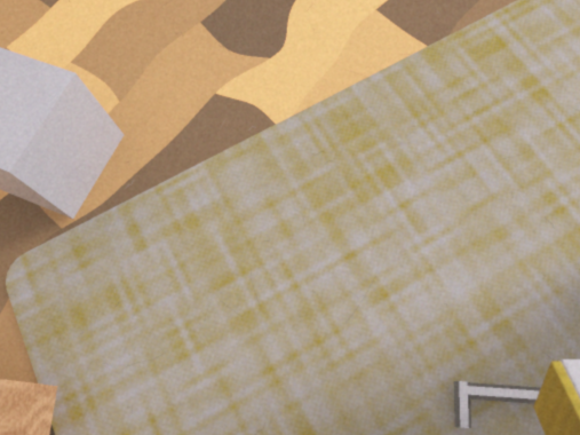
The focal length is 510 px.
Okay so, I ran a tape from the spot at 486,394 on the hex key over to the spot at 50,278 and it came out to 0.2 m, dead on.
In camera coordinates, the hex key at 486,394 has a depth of 0.199 m.
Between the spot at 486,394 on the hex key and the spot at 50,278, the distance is 0.2 m.
